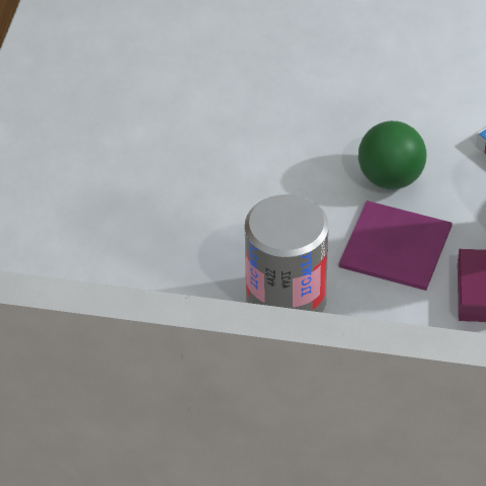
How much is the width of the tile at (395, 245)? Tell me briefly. About 0.09 meters across.
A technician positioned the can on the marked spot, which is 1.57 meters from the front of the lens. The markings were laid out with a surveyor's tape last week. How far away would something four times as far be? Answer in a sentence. That would be 6.28 meters.
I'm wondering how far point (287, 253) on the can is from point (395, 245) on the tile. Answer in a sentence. It comes to 0.18 meters.
